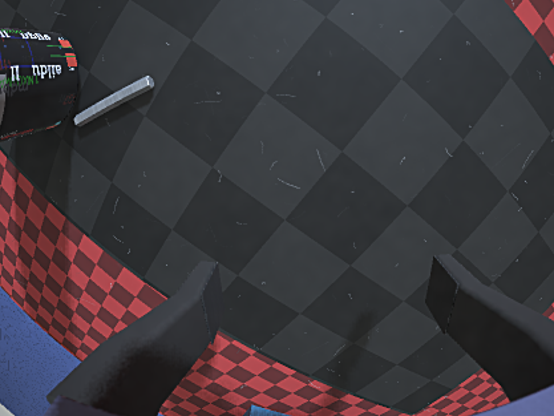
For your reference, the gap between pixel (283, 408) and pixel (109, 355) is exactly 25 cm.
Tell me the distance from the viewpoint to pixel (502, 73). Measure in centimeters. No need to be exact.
14 cm
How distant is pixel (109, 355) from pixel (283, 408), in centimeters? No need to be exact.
25 cm
